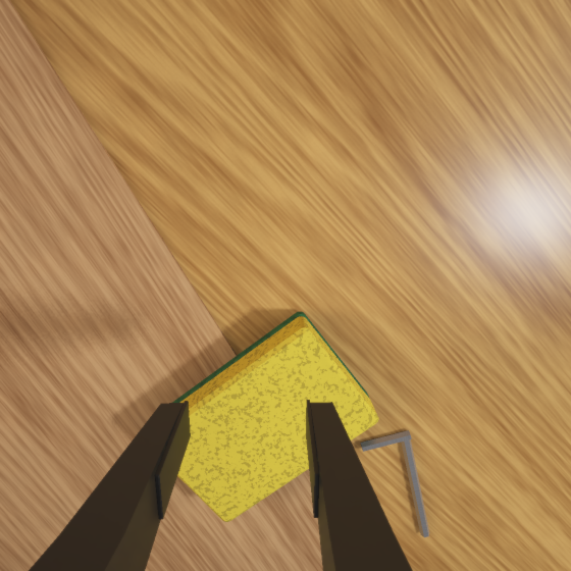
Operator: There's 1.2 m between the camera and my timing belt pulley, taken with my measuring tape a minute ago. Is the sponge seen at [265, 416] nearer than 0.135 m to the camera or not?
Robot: No
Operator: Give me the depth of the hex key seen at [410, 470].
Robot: About 0.236 m
